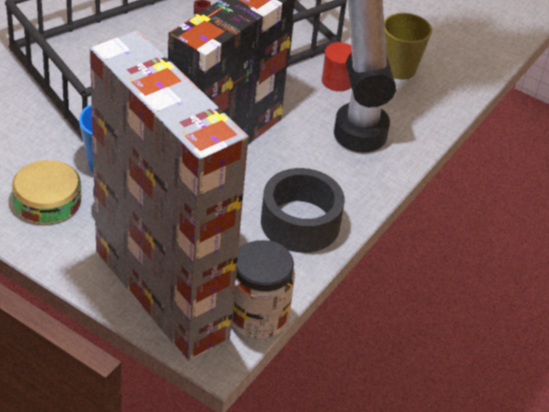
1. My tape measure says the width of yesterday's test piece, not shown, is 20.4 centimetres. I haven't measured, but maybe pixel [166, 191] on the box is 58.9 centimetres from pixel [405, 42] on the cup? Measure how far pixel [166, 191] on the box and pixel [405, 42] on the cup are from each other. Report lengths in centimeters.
57.9 centimetres
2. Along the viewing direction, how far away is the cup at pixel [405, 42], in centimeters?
164.9 centimetres
